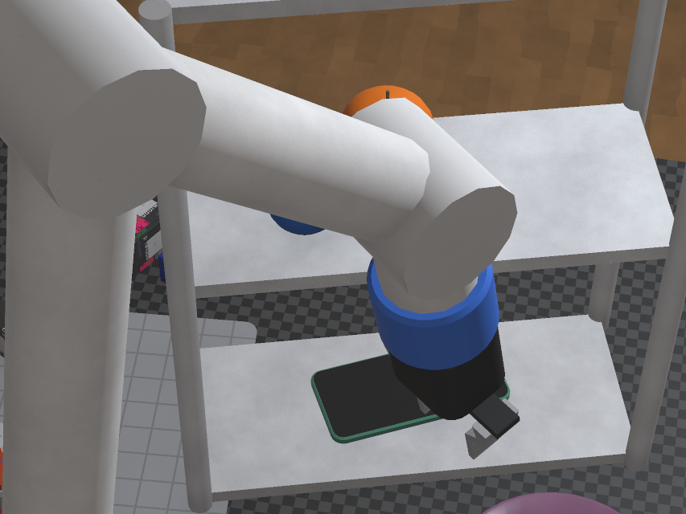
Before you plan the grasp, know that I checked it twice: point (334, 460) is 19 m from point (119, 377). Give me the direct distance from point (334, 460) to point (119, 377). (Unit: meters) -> 19 m can't be right. It looks like about 0.648 m.
